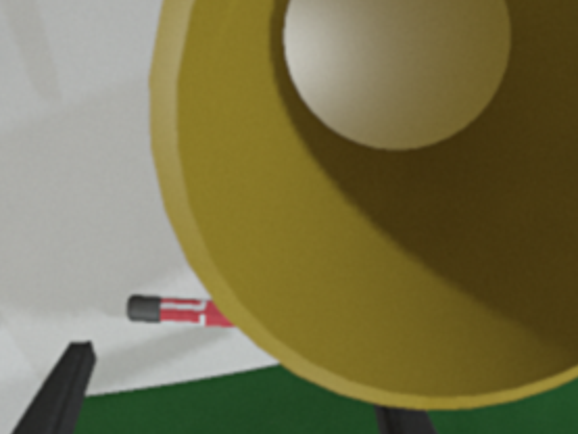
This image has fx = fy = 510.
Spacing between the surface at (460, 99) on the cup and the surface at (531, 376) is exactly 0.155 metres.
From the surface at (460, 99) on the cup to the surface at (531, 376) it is 0.155 metres.
